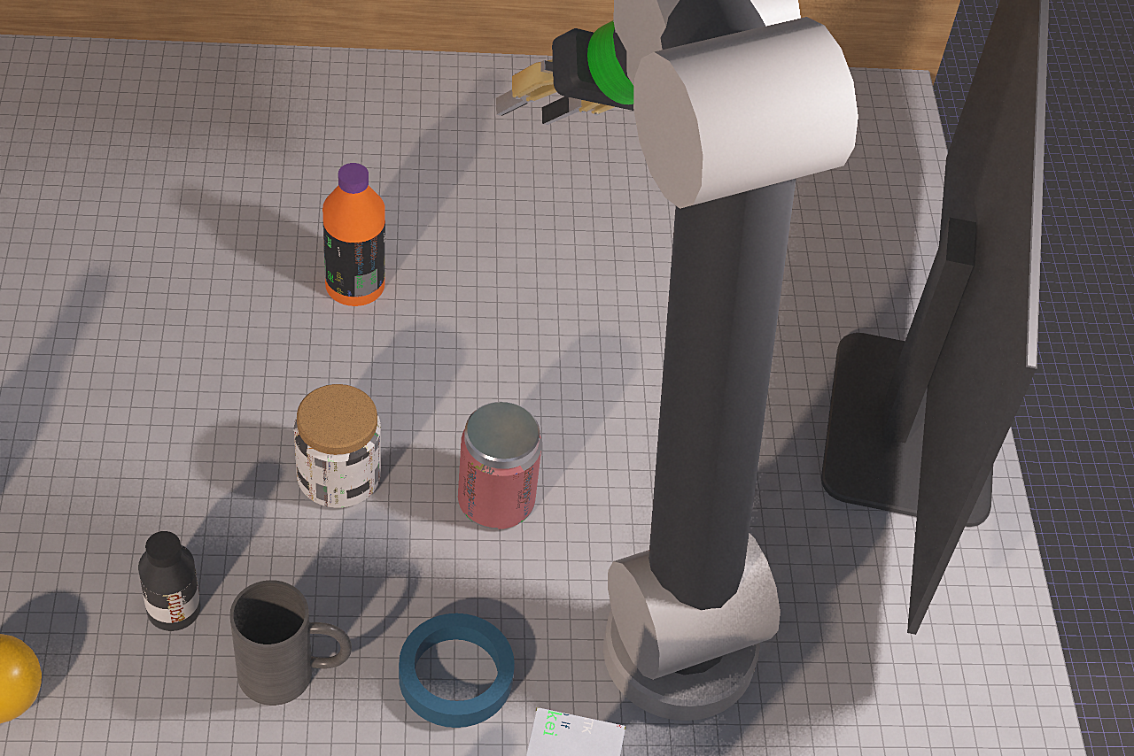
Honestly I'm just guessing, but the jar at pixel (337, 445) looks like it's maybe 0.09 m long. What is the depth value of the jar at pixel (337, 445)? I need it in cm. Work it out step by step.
Actual span ≈ 11.9 cm
Endpoints: (337, 384), (337, 506)
Apparent span = 506 − 384 = 122 px
Focal length ≈ 1820 px
Distance from the camera = focal length × actual span / apparent span = 1820 × 11.9 / 122 = 177.5 cm
